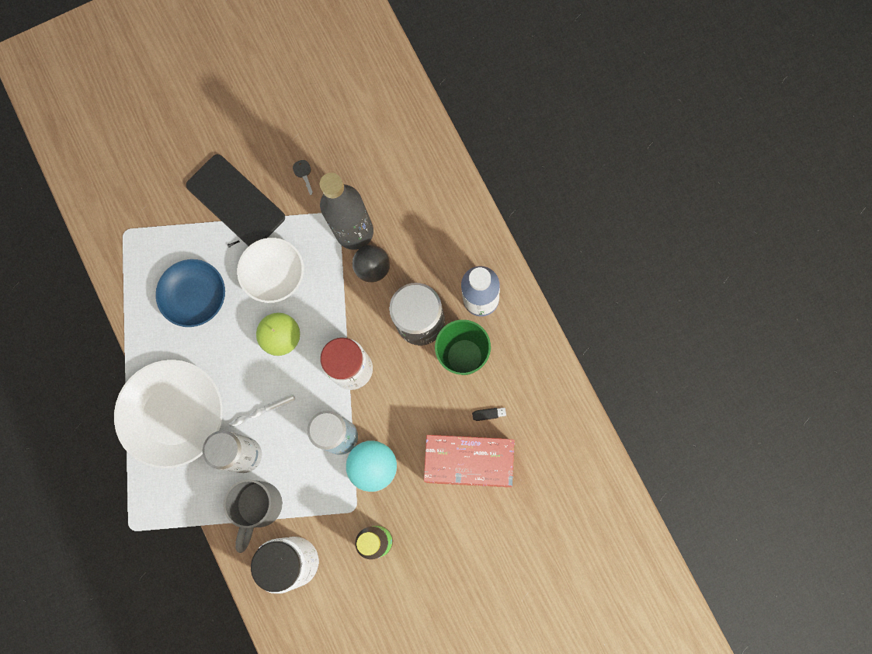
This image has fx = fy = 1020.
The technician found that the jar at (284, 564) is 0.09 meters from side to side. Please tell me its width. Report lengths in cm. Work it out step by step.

Actual size = 9.0 cm (given)
No estimate is needed, so the answer is 9.0 cm.
